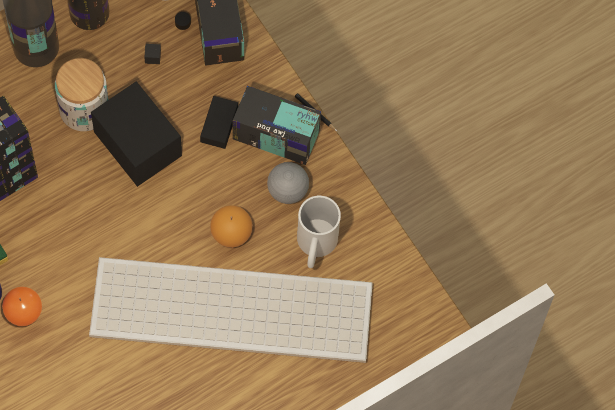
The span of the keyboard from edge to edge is 0.13 m.
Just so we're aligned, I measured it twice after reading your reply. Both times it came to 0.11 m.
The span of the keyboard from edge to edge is 0.11 m.
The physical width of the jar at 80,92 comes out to 0.07 m.
